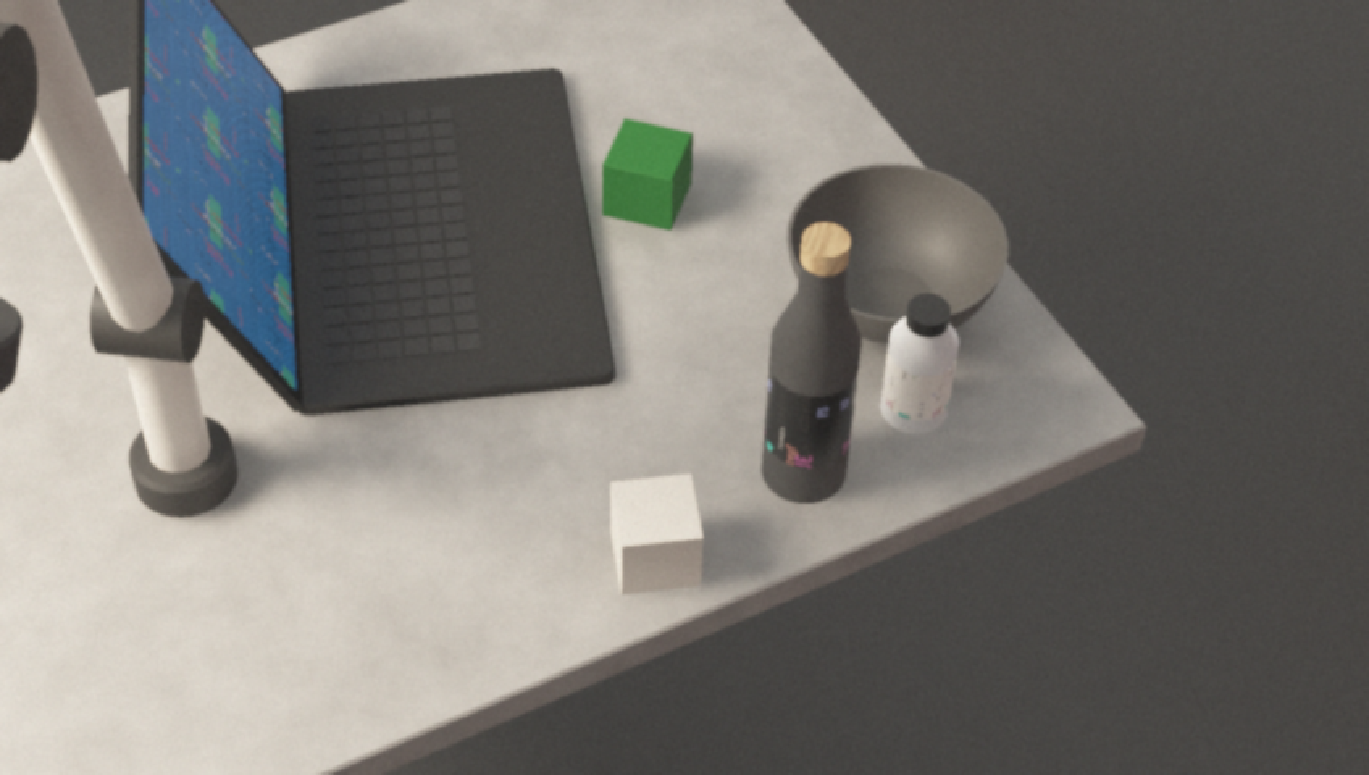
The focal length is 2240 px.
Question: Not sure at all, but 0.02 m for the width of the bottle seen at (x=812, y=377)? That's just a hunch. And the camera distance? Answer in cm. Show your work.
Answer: Real size ≈ 5.8 cm
Edge pixels: (769, 359), (857, 366)
Apparent size = √((857 − 769)² + (366 − 359)²) = 88 px
Distance = focal length × real size / apparent size = 2240 × 5.8 / 88 = 147.6 cm
